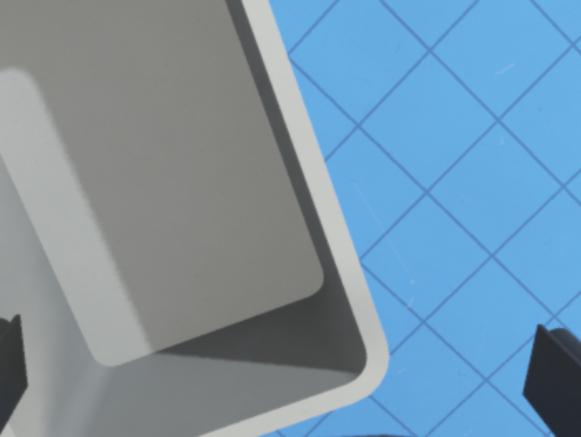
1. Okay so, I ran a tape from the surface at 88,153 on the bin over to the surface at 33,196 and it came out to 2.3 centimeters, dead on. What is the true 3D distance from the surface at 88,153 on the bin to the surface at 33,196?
I get 2.3 centimeters.
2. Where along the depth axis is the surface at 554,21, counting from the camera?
That's 17.9 centimeters.
